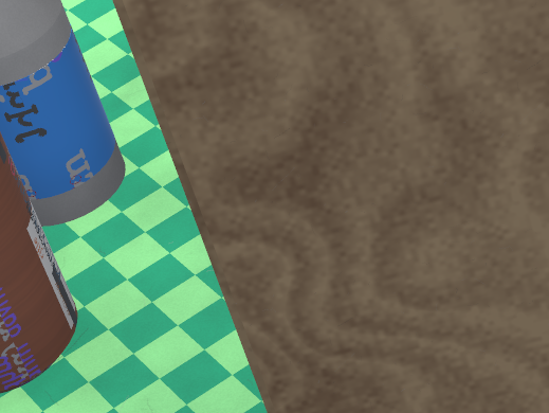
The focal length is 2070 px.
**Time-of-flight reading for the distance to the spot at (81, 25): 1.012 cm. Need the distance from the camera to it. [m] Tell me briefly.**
1.012 cm can't be right. It looks like about 1.012 metres.

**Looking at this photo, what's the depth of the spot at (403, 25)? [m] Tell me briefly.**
Roughly 0.522 metres from the viewpoint.

